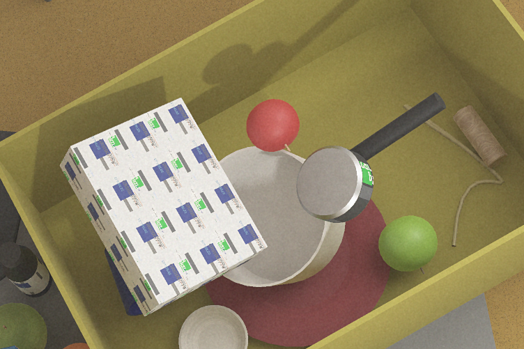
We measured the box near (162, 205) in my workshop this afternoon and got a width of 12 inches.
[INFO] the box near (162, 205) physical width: 12 inches
